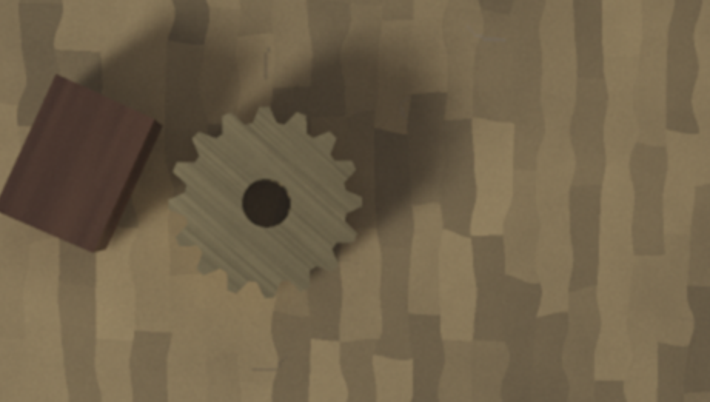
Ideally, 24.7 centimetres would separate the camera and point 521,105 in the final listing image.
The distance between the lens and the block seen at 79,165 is 17.4 centimetres.
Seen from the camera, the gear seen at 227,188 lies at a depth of 17.7 centimetres.
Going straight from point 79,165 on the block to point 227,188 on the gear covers 3.2 centimetres.
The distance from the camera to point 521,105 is 20 centimetres.
